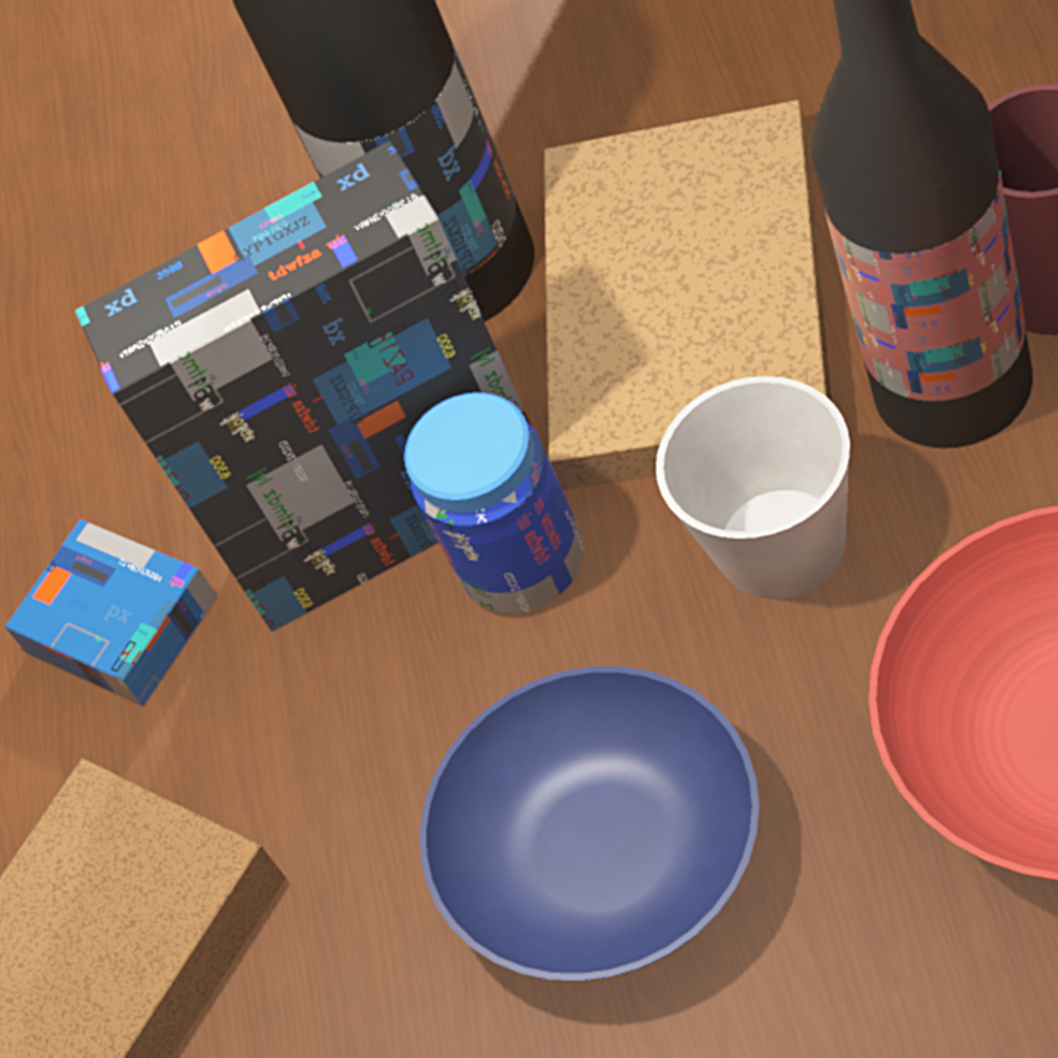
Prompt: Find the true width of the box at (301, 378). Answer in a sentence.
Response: The width across the box at (301, 378) works out to 16.1 centimeters.

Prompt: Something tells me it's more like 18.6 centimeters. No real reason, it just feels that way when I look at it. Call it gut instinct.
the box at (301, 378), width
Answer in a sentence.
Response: The true width of the box at (301, 378) is 16.1 centimeters.

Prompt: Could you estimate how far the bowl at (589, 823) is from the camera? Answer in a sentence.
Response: The camera sees the bowl at (589, 823) at a depth of 115.3 centimeters.

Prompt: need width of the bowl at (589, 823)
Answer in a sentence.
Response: Width-wise, the bowl at (589, 823) comes in at 15.1 centimeters.

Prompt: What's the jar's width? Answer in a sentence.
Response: The jar has a width of 6.2 centimeters.

